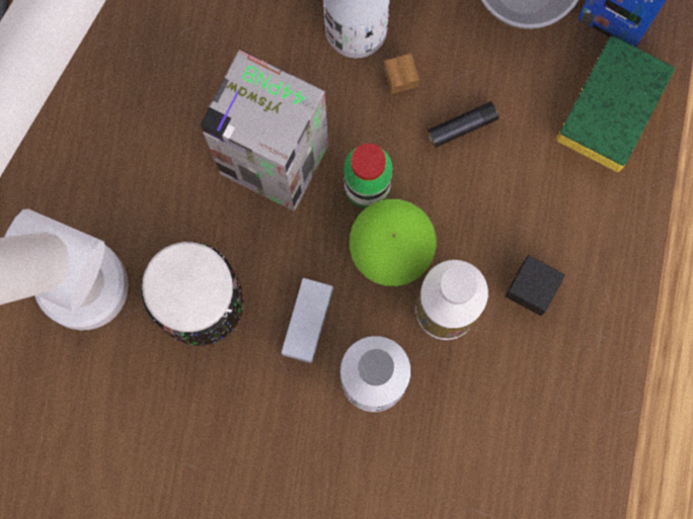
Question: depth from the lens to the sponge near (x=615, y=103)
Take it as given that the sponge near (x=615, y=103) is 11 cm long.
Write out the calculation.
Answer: Real span ≈ 11.0 cm (as stated)
Edge pixels: (588, 156), (643, 51)
Apparent span = √((643 − 588)² + (156 − 51)²) = 119 px
Focal length ≈ 1570 px
Distance from the camera = focal length × real span / apparent span = 1570 × 11.0 / 119 = 145.1 cm
